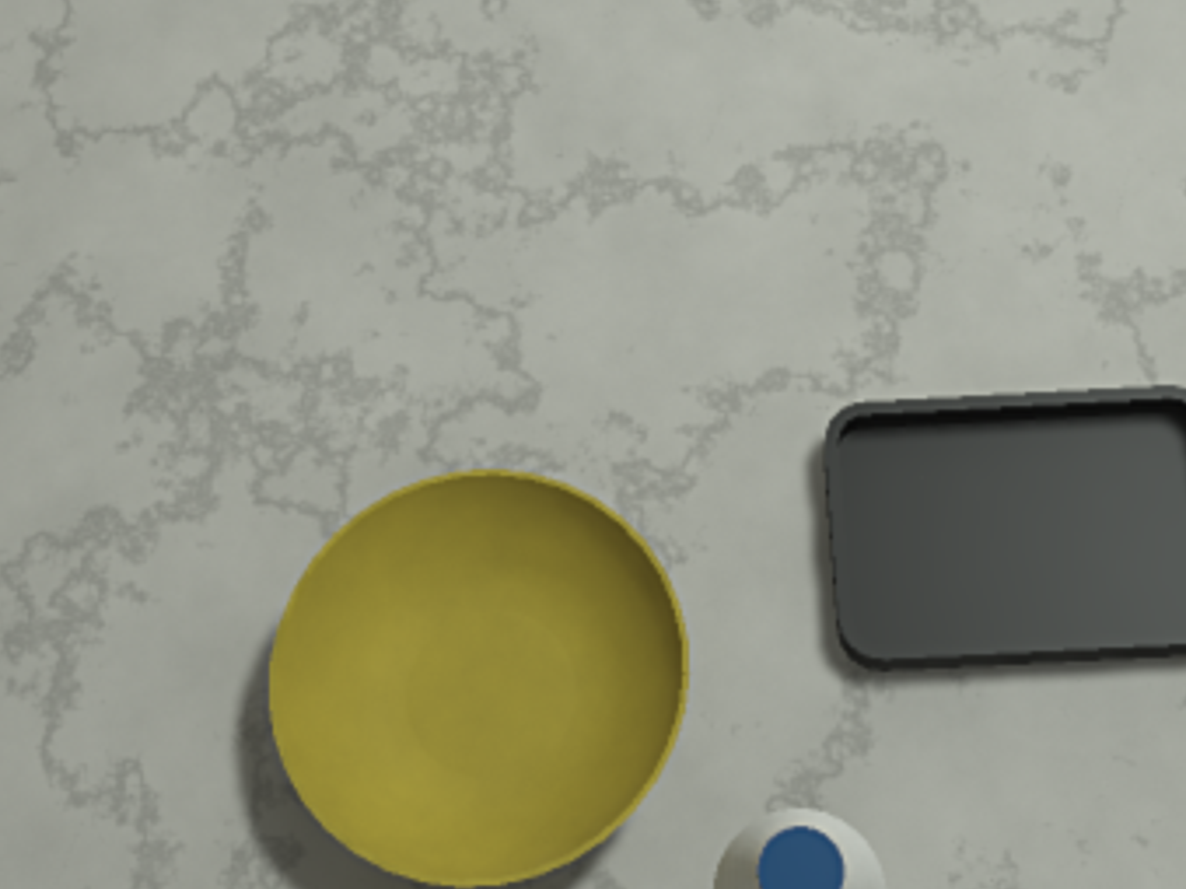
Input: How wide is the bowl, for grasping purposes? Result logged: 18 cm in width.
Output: 18 cm
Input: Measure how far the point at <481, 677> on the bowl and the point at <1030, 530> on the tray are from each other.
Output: 25.8 cm
